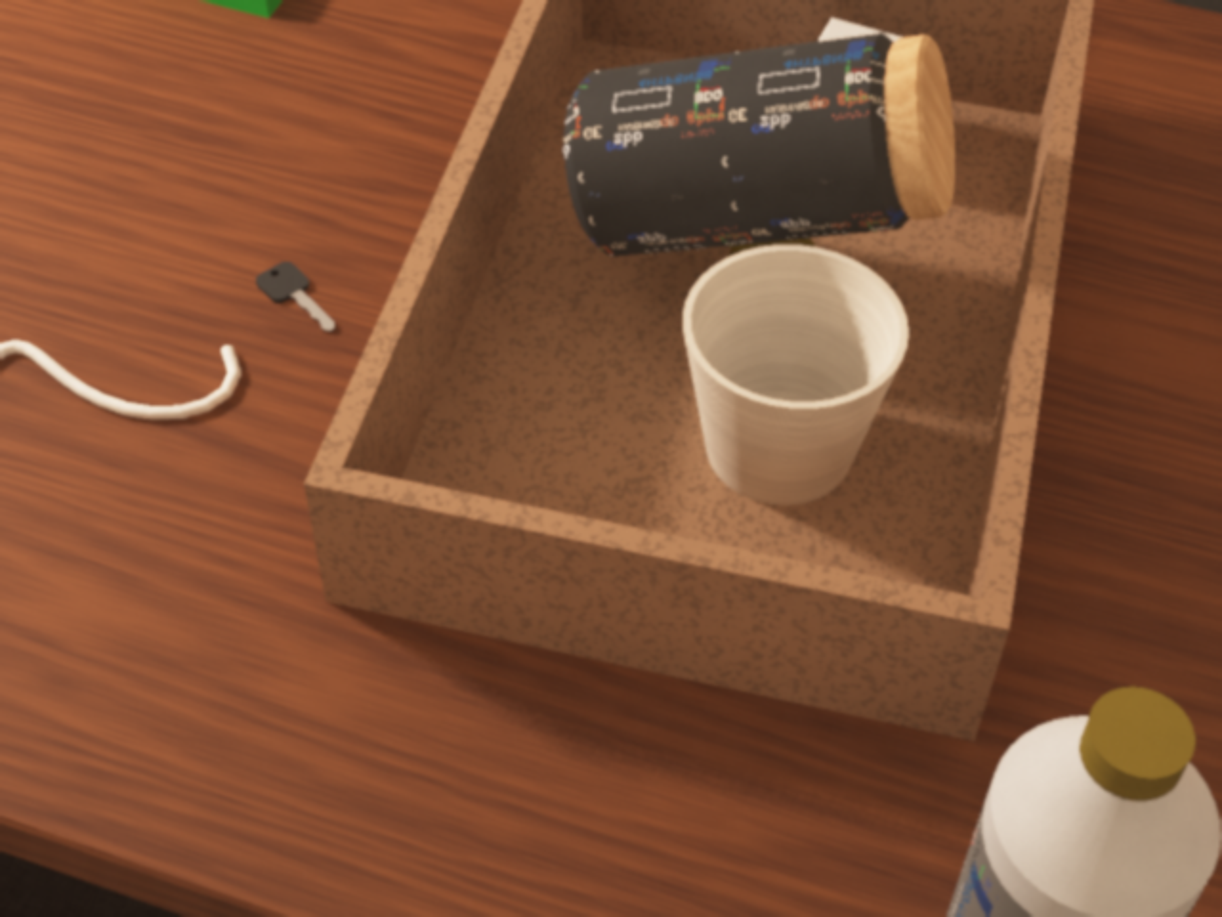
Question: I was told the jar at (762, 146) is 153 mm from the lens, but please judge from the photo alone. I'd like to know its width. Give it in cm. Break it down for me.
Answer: Distance from the camera: about 77.8 cm
Edge pixels: (749, 50), (768, 242)
Size in pixels = sqrt((768 - 749)^2 + (242 - 50)^2) = 193 px
Focal length: about 1860 px
Physical size = distance from the camera * size in pixels / focal length = 77.8 * 193 / 1860 = 8.1 cm
